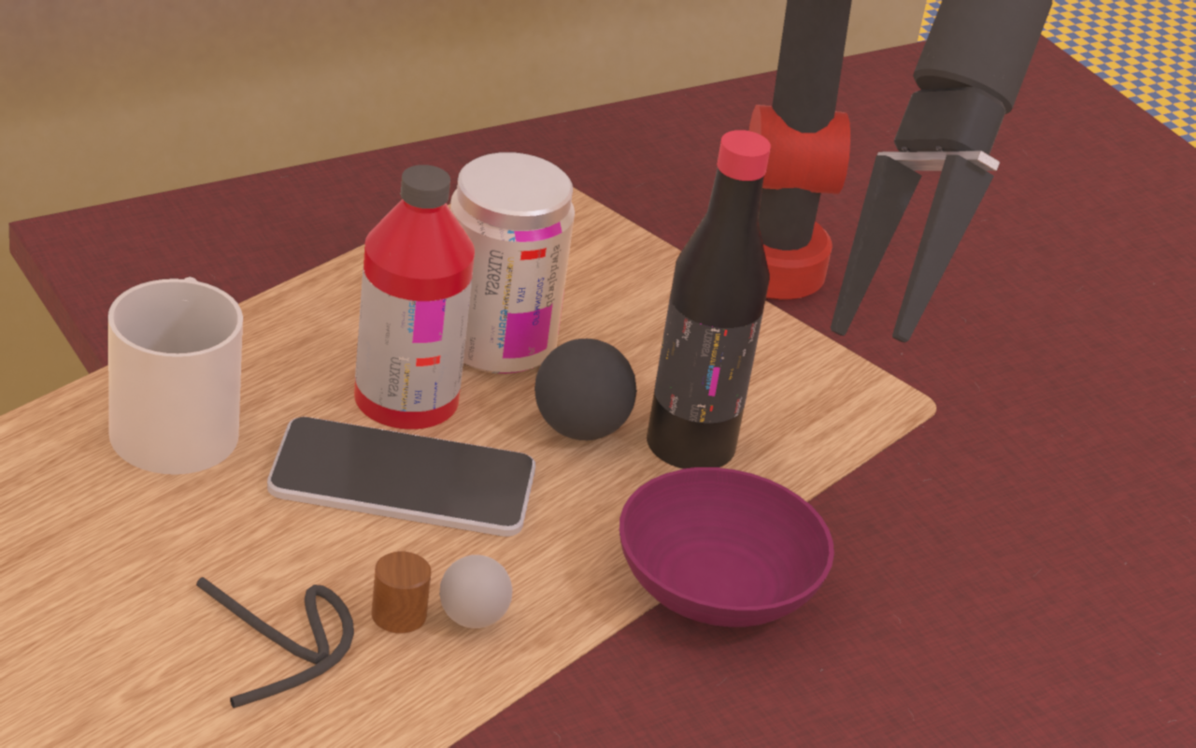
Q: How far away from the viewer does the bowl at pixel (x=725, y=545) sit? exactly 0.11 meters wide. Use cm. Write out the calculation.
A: Actual span: about 11.0 cm (given)
Edges: (620, 524), (829, 570)
Span in the image = sqrt((829 - 620)^2 + (570 - 524)^2) = 214 px
Focal length: about 2330 px
Depth = focal length * actual span / span in the image = 2330 * 11.0 / 214 = 119.8 cm
